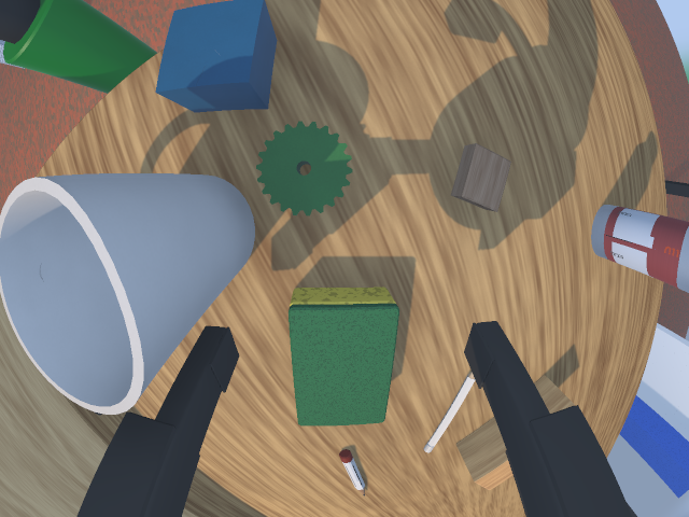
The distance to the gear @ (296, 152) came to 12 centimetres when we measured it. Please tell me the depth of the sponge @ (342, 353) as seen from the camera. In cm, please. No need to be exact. approx. 14 centimetres
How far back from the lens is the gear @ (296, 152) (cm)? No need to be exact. 12 centimetres
